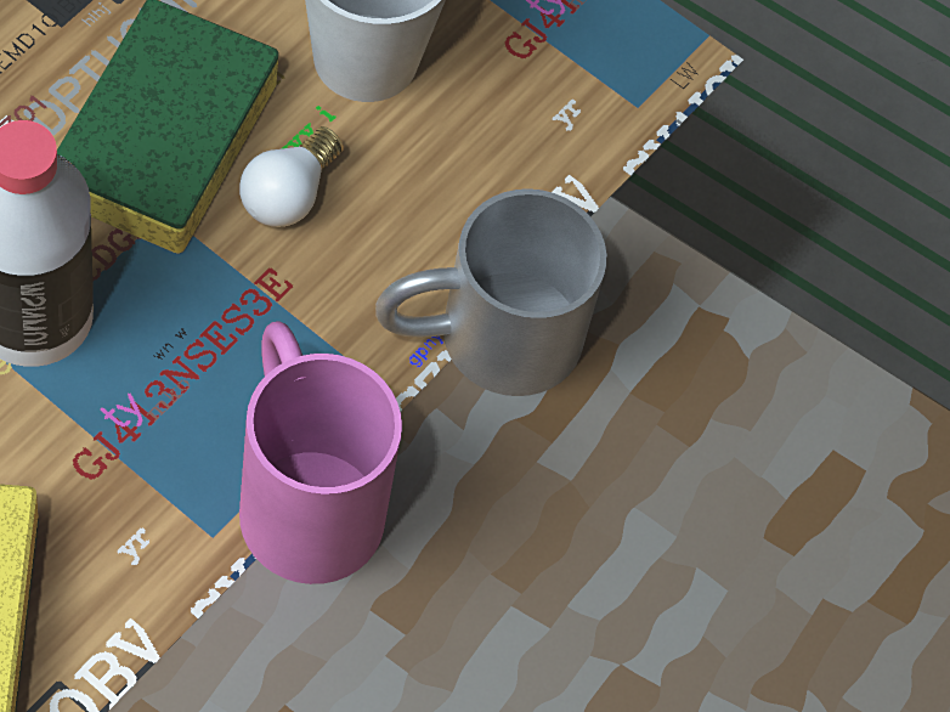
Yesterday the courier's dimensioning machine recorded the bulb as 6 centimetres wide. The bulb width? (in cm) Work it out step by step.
Real size ≈ 6.0 cm (from the question)
There's nothing to calculate: the width is 6.0 cm.
